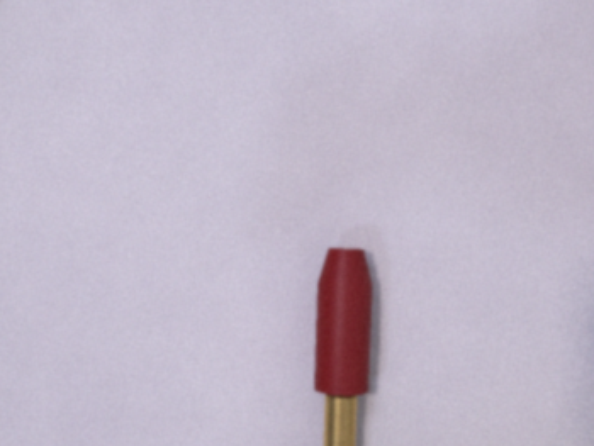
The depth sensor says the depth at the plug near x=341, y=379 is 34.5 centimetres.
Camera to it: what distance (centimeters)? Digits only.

34.5

